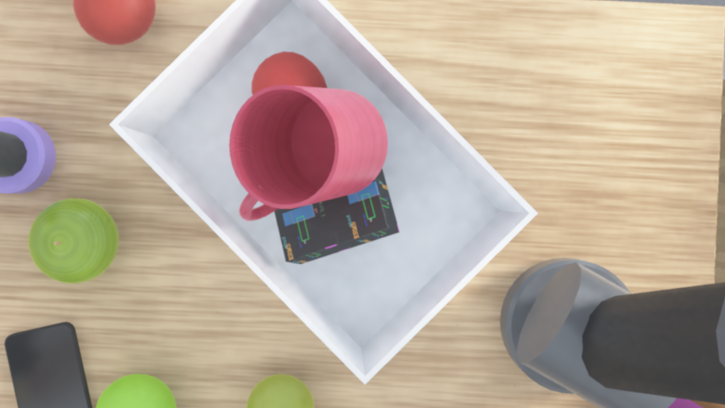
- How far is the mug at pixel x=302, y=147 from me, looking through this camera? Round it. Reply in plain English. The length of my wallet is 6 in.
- I'd estimate 26 in.
